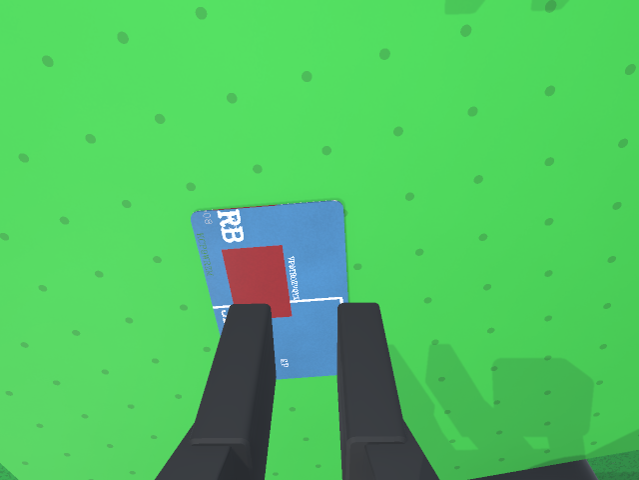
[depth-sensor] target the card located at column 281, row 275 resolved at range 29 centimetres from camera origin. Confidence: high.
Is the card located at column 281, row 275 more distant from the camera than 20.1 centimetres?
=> yes
